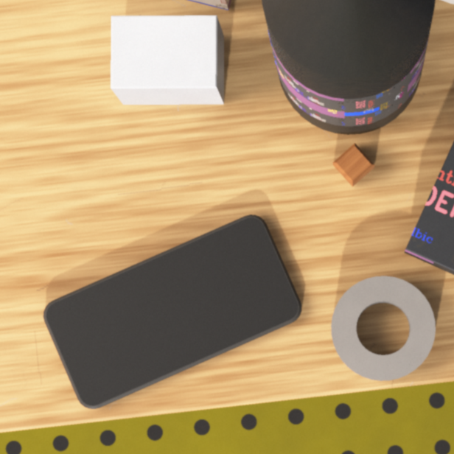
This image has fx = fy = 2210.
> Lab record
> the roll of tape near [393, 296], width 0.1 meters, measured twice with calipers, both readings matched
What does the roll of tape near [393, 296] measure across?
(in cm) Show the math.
True size ~ 10.0 cm, as given
No estimate is needed, so the answer is 10.0 cm.
